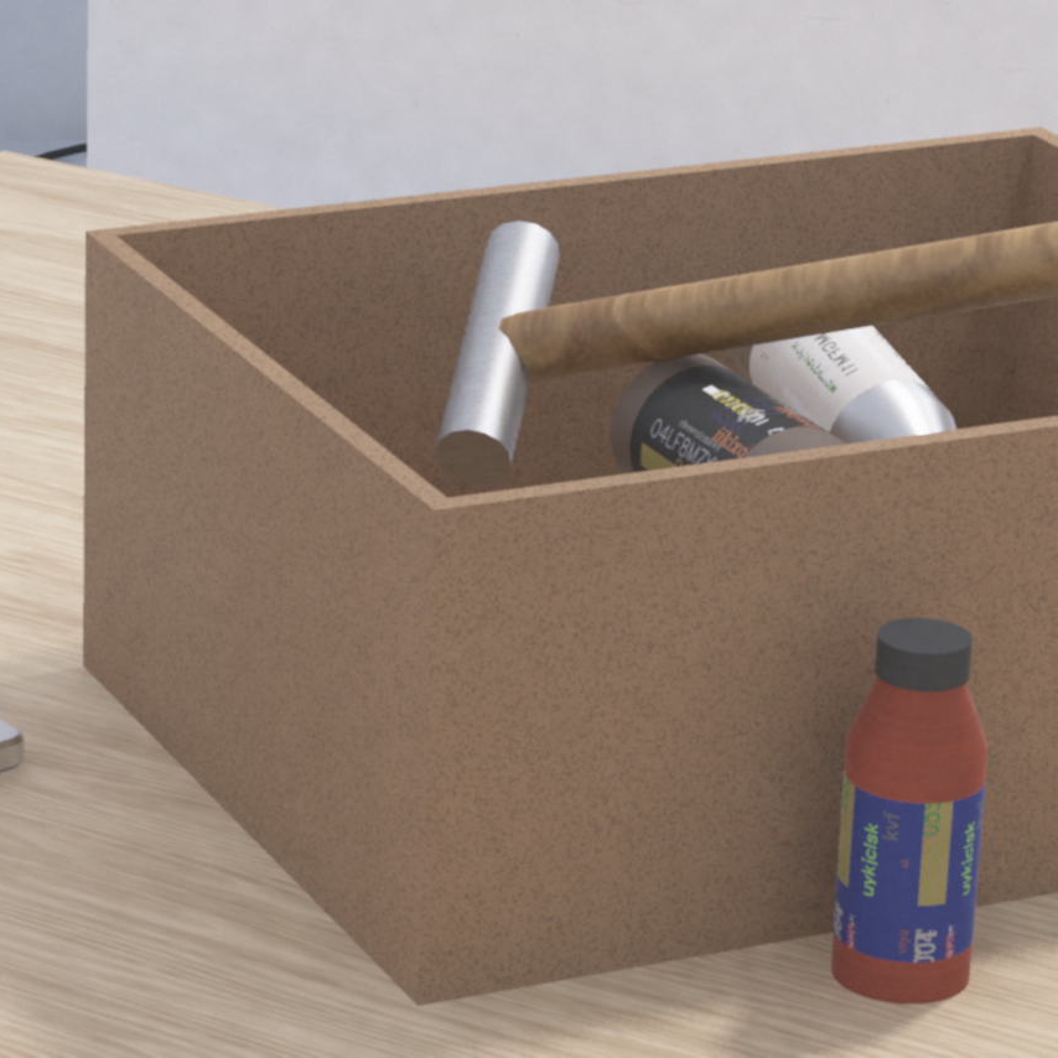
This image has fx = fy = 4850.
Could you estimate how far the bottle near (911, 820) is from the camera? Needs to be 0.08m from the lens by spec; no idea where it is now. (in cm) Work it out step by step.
Real size ≈ 4.5 cm
Endpoints: (841, 805), (982, 816)
Size in the image = √((982 − 841)² + (816 − 805)²) = 141 px
Depth = focal length × real size / size in the image = 4850 × 4.5 / 141 = 154.8 cm
